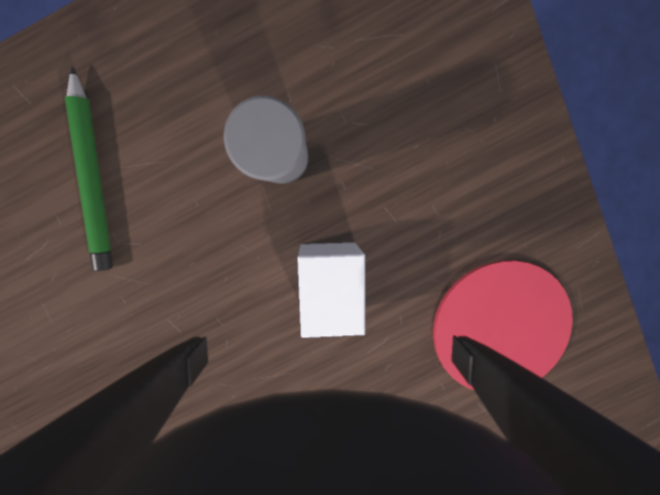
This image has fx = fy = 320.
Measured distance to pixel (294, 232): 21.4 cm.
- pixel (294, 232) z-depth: 21.4 cm
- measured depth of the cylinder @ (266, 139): 12.8 cm
